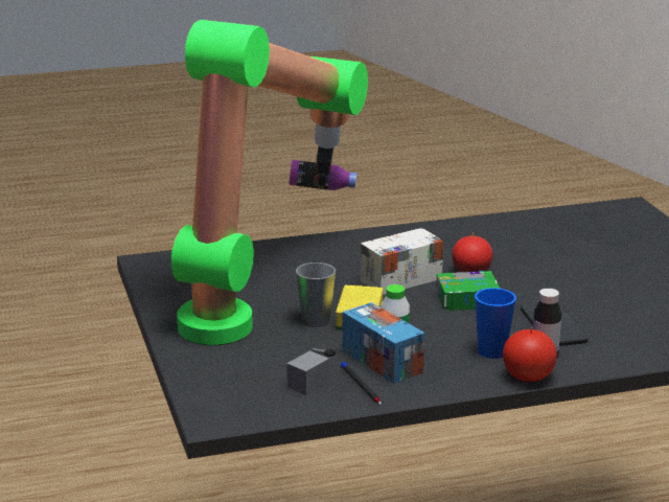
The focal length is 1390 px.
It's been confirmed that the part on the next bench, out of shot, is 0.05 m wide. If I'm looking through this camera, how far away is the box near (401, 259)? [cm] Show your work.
Physical size ≈ 10.0 cm
Opposite edges: (395, 234), (408, 288)
Apparent size = √((408 - 395)² + (288 - 234)²) = 56 px
Distance from the camera = focal length · physical size / apparent size = 1390 · 10.0 / 56 = 248.2 cm
